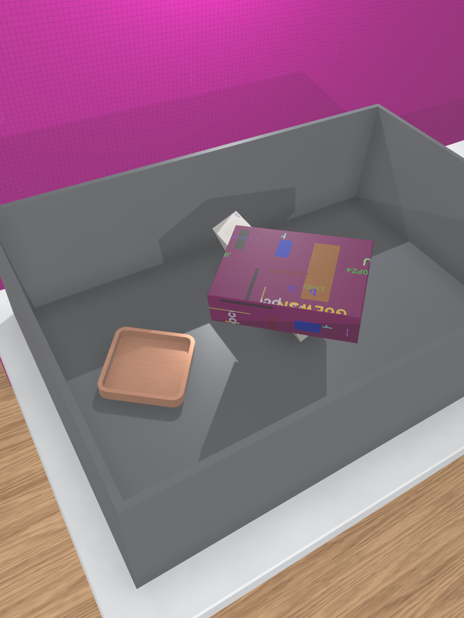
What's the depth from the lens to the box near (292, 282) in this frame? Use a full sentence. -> Relative to the camera, the box near (292, 282) sits at a depth of 59.7 cm.
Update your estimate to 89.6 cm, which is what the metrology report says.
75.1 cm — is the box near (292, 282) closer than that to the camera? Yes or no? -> no
